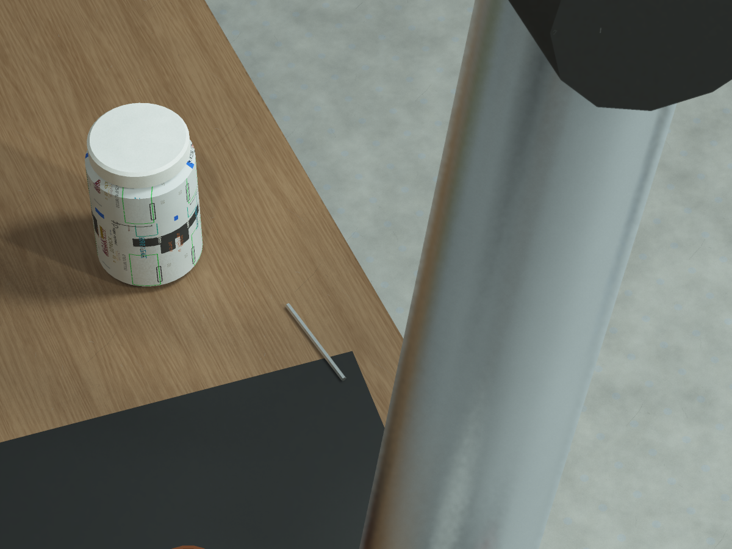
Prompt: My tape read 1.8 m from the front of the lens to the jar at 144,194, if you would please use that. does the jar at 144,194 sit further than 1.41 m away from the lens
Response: Yes.

